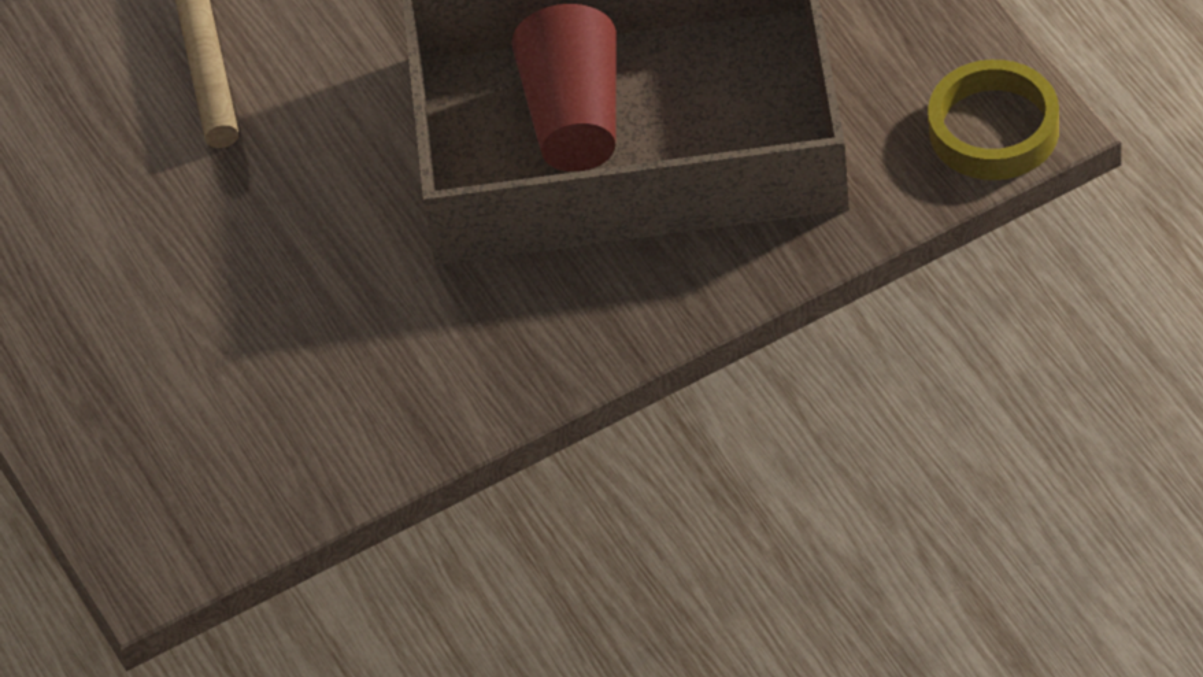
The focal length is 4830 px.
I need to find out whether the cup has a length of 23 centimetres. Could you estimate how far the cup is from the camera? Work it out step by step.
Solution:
True size ≈ 12.3 cm
Endpoints: (564, 4), (564, 170)
Size in the image = 170 − 4 = 166 px
Distance from the camera = focal length × true size ÷ size in the image = 4830 × 12.3 ÷ 166 = 357.9 cm
